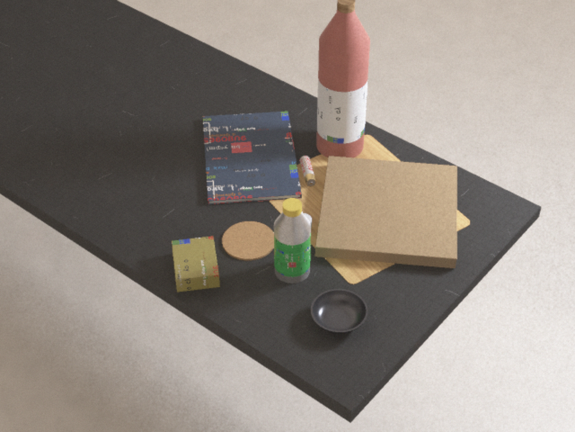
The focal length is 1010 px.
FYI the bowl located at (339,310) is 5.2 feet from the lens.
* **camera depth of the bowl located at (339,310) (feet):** 5.2
